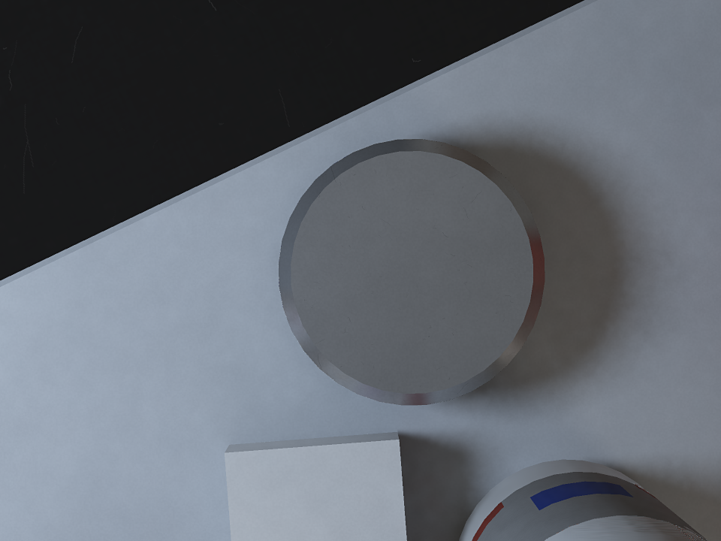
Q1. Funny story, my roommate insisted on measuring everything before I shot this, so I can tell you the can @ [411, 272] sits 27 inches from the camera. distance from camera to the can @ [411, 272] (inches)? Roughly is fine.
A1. 27

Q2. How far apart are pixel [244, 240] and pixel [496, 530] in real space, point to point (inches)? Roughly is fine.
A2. 6

